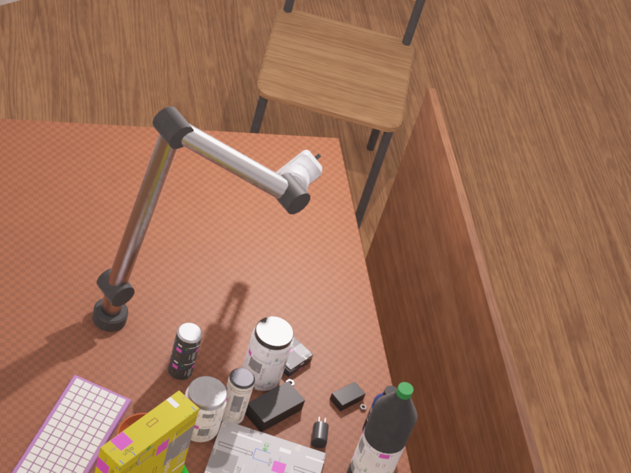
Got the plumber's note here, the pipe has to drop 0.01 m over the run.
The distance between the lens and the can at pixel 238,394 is 3.16 m.
